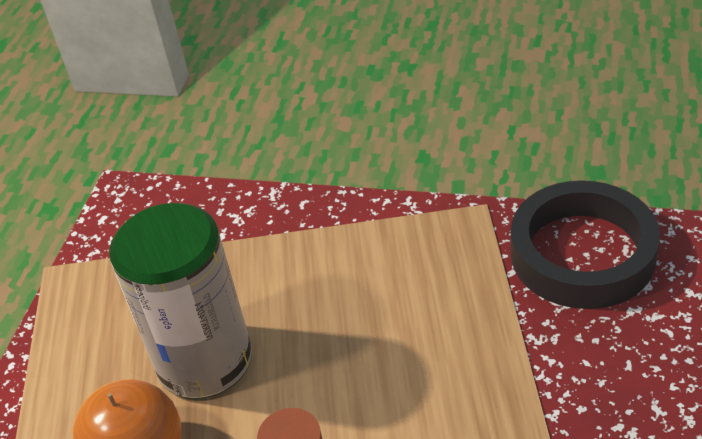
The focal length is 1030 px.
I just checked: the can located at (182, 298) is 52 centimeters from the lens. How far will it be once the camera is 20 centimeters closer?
32 centimeters
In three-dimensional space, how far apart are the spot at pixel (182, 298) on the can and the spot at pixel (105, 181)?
23.2 centimeters
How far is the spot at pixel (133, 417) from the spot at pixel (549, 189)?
29 centimeters
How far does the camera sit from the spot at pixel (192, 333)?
53.9 centimeters
